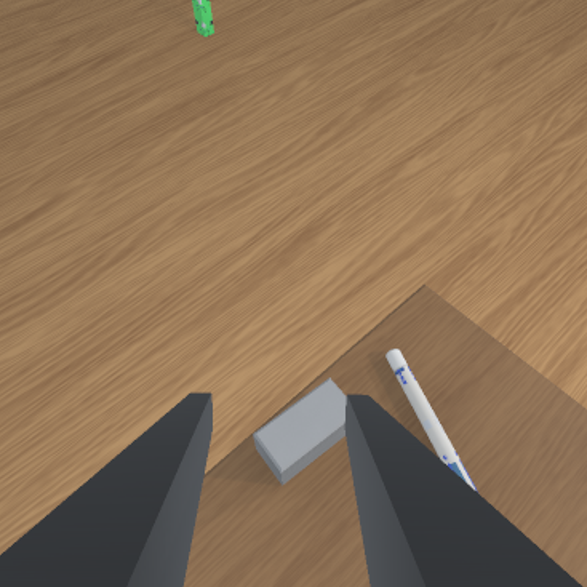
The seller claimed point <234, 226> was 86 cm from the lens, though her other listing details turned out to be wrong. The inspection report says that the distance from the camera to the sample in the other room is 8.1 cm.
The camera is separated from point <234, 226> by 139.7 cm.
